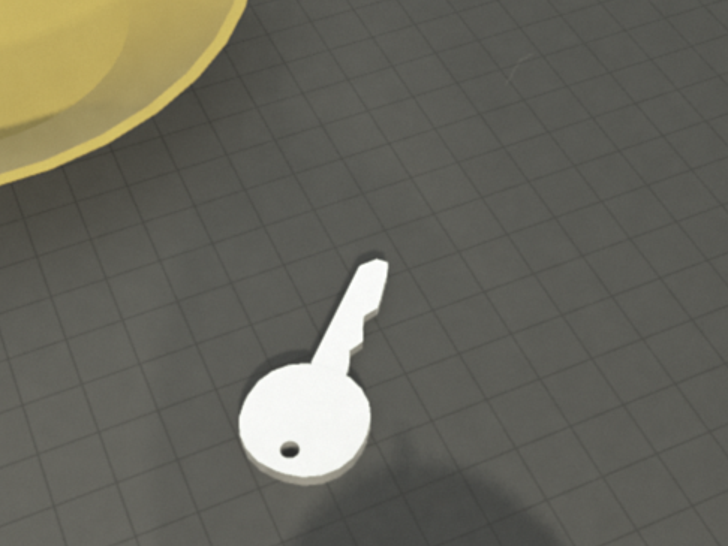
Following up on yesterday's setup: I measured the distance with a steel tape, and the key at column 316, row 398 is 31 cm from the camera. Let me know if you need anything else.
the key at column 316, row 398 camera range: 31 cm.
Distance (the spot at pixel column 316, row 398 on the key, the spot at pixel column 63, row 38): 17 cm.
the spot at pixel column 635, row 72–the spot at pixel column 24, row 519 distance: 24 cm.
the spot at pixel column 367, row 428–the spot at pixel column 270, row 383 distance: 3 cm.
